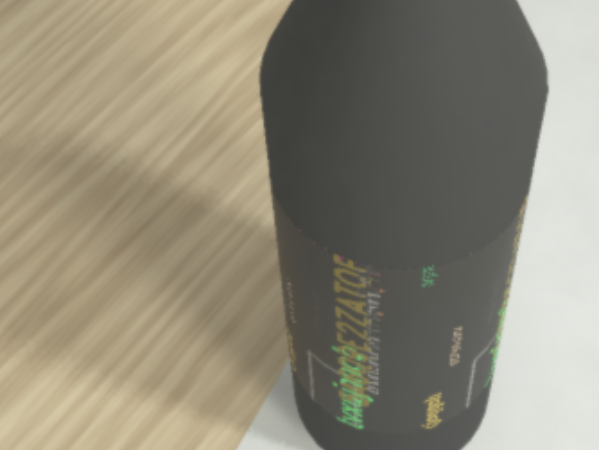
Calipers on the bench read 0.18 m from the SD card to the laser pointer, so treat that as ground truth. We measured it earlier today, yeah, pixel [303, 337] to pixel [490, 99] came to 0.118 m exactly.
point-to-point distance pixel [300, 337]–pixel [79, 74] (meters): 0.201
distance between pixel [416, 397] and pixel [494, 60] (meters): 0.131
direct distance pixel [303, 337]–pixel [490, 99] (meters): 0.118
